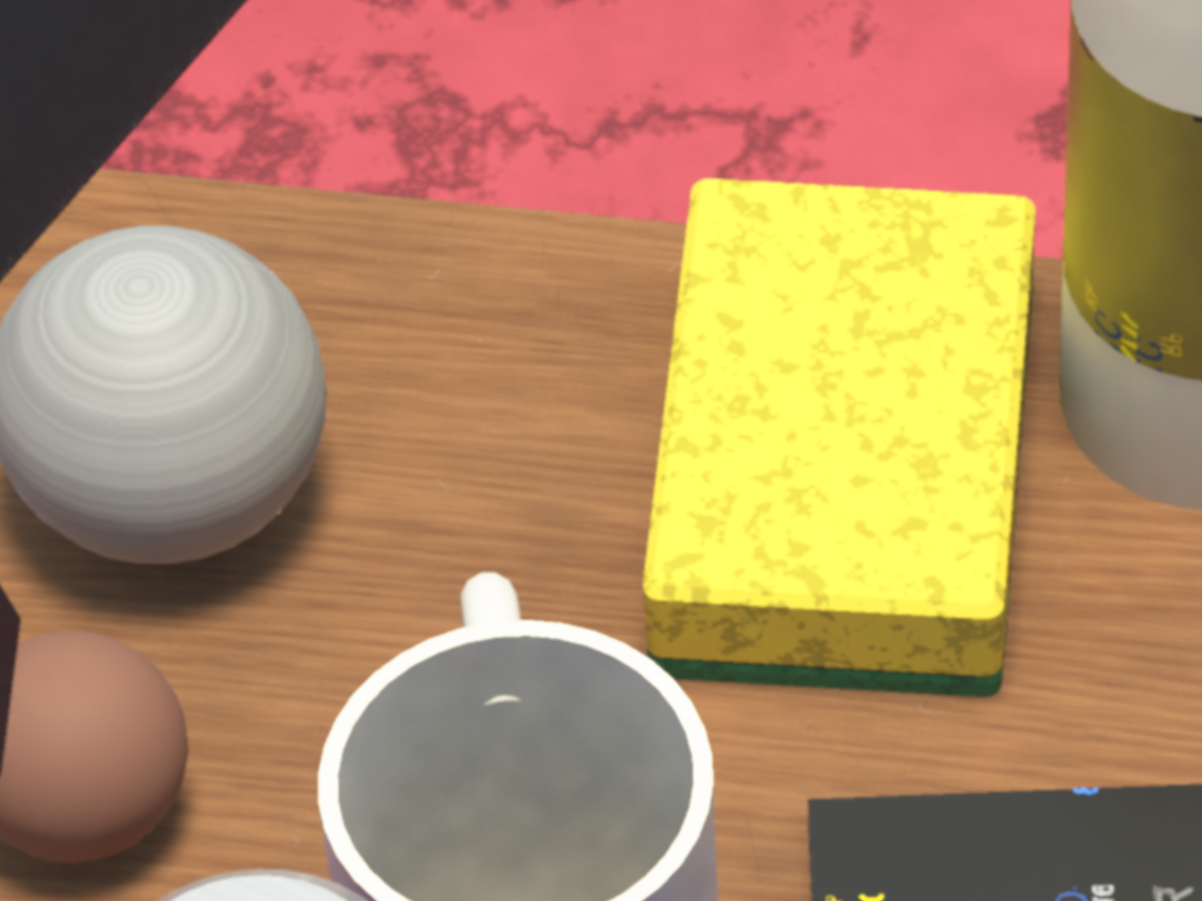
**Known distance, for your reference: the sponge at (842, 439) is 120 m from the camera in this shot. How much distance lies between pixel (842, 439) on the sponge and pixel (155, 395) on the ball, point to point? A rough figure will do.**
13 centimetres.

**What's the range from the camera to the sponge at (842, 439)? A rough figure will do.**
I think there's been a mix-up: it looks like 117 centimetres, not 120 m.

